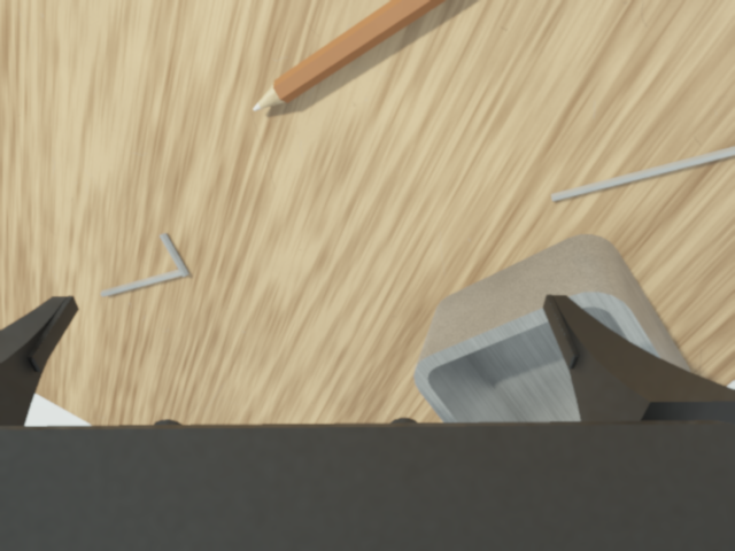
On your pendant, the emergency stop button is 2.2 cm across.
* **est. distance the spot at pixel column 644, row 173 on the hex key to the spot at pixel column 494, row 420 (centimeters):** 13
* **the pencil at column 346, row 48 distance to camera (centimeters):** 20.6
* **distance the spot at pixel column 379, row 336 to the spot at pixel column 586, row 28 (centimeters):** 16.9
